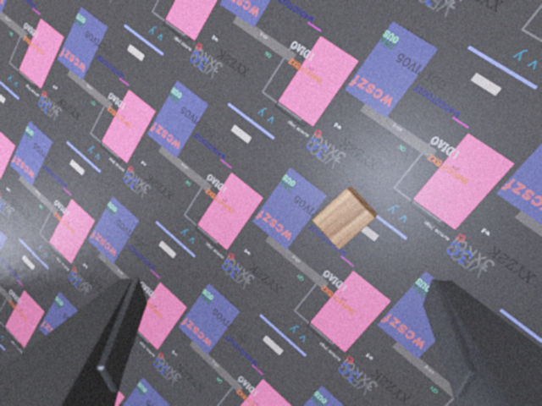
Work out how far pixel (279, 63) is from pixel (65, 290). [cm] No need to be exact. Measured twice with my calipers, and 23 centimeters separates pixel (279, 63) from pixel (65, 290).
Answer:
23 centimeters.
